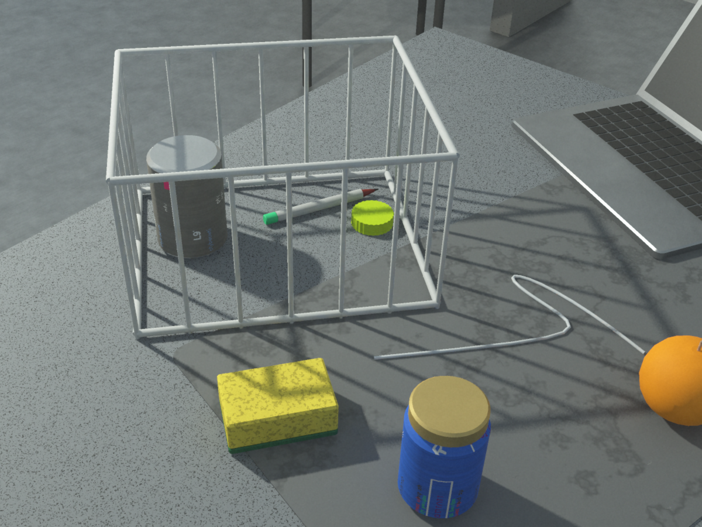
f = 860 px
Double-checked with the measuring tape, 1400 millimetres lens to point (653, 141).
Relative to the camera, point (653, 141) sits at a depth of 1400 millimetres.
